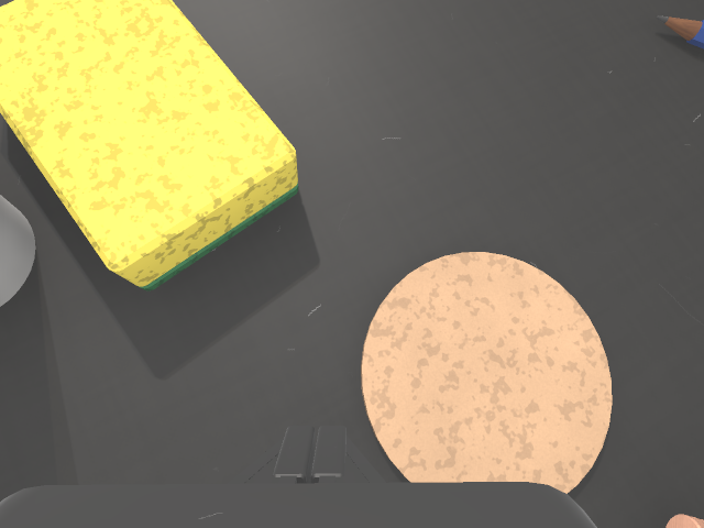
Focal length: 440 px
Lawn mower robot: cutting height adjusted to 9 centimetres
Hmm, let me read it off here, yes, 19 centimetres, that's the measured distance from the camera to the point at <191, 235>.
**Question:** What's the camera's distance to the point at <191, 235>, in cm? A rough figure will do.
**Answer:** 19

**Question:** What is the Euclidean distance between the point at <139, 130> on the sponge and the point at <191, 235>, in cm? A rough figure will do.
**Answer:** 5

